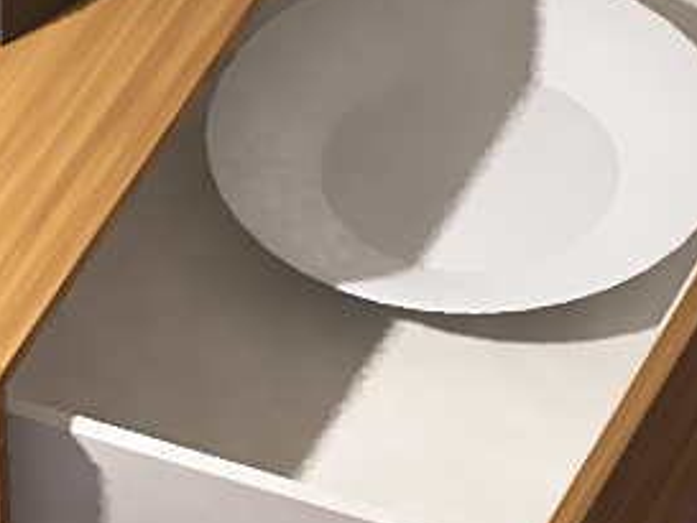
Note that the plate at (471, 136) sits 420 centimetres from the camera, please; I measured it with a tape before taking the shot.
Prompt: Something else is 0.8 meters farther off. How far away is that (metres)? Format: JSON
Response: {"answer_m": 5}

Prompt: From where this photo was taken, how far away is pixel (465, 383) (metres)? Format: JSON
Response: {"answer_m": 4.08}

